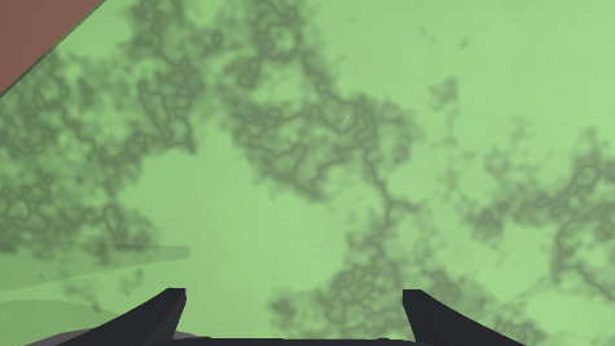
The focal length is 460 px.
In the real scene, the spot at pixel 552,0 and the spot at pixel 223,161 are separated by 13.2 cm, point to point.
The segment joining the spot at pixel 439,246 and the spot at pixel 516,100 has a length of 6.2 cm.
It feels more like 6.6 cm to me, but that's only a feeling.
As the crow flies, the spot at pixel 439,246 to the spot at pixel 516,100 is 6.2 cm.
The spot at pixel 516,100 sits 17.2 cm from the camera.
